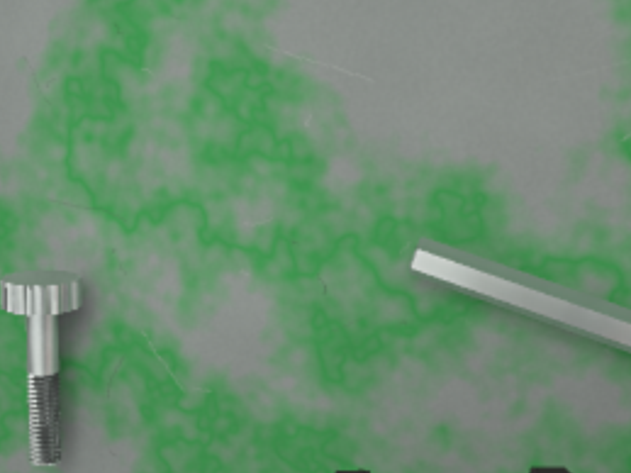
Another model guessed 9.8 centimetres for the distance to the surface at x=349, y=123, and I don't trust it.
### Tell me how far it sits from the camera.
14.8 centimetres.

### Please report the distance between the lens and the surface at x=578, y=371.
14.5 centimetres.

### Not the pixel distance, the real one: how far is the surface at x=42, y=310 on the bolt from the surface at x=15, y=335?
2.2 centimetres.

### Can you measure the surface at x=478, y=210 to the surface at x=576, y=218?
1.6 centimetres.

